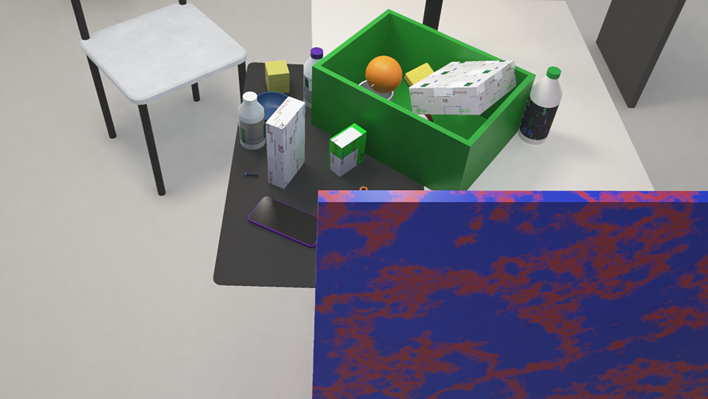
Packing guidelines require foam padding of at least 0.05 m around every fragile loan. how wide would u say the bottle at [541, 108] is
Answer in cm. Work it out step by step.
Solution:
Depth ≈ 154.2 cm
Edge pixels: (528, 100), (556, 109)
Size in pixels = √((556 - 528)² + (109 - 100)²) = 29 px
Focal length ≈ 680 px
Real size = depth × size in pixels / focal length = 154.2 × 29 / 680 = 6.6 cm
